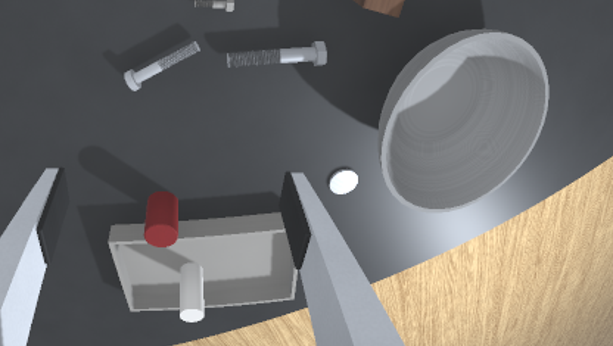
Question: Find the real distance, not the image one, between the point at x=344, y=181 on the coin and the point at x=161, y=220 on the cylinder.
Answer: 12.3 cm

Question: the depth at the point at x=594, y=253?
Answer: 193 cm

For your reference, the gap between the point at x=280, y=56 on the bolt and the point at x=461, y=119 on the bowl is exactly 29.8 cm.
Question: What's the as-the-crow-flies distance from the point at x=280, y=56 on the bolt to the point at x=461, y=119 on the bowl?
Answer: 29.8 cm

